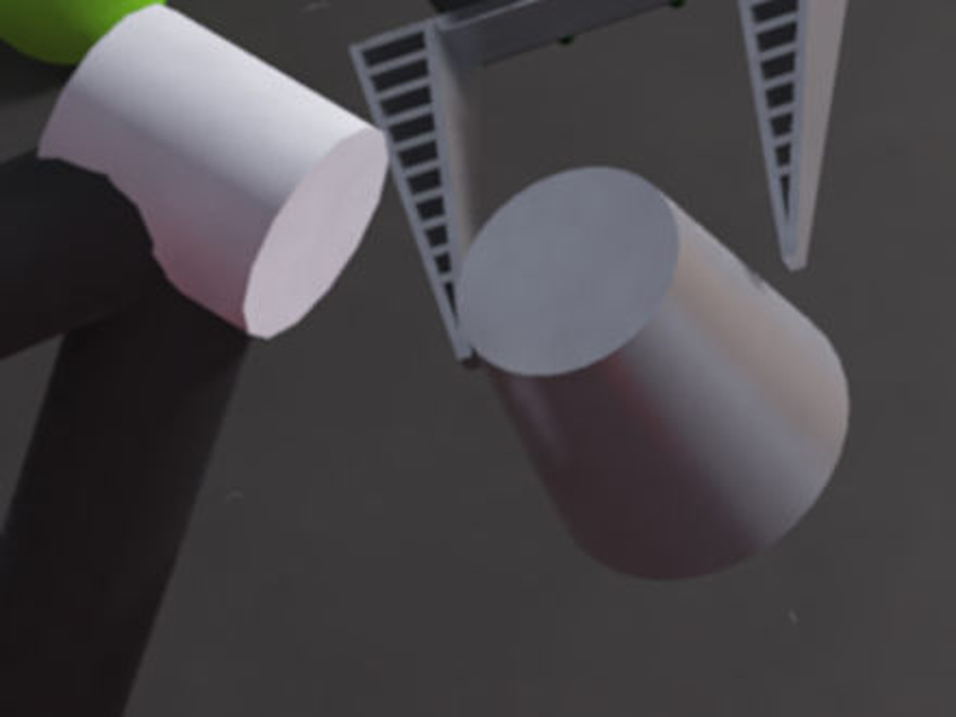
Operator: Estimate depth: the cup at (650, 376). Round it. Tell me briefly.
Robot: The depth at the cup at (650, 376) is 93 centimeters.
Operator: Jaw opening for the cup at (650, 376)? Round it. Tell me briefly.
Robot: Edge to edge, the cup at (650, 376) spans 8 centimeters.
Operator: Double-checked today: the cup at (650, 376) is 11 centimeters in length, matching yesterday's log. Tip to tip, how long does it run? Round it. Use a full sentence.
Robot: The overall length of the cup at (650, 376) works out to 11 centimeters.
